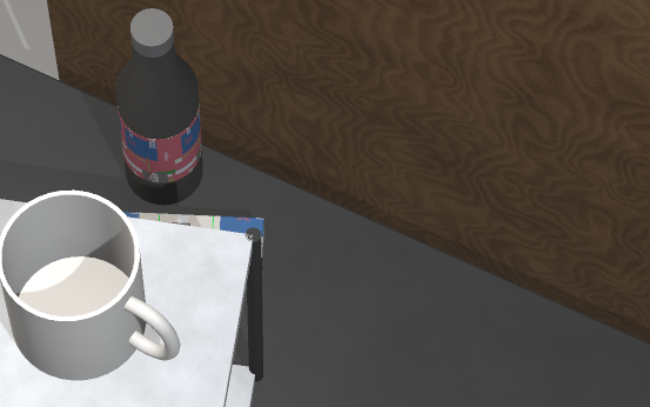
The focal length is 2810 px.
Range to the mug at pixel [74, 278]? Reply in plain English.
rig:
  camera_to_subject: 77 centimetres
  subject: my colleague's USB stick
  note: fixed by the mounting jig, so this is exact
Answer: The scene depth at the mug at pixel [74, 278] is 185 centimetres.
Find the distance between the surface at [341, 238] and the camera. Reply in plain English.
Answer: The depth of the surface at [341, 238] is 215 centimetres.
